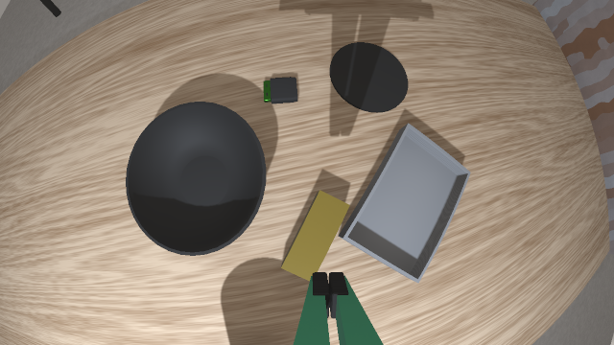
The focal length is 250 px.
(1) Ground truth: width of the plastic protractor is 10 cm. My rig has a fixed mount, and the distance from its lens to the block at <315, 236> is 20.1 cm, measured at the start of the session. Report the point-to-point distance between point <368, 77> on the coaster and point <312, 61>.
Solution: Straight line: 6.3 cm.
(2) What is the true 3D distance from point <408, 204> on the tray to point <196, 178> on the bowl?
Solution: I get 20.6 cm.
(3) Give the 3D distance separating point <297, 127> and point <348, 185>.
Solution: Straight line: 7.3 cm.
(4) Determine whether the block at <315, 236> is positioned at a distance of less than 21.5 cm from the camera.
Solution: yes
